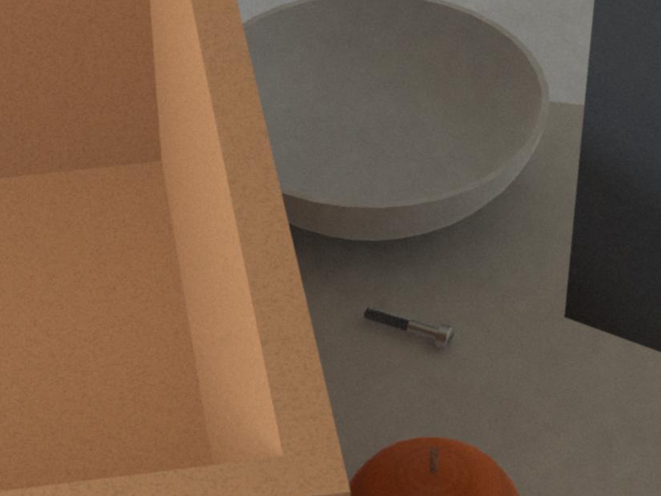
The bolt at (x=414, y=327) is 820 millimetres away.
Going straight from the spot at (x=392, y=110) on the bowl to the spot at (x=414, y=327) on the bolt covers 138 millimetres.
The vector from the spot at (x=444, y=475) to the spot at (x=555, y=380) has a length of 128 millimetres.
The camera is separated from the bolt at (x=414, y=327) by 820 millimetres.
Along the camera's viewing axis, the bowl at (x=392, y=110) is 924 millimetres out.
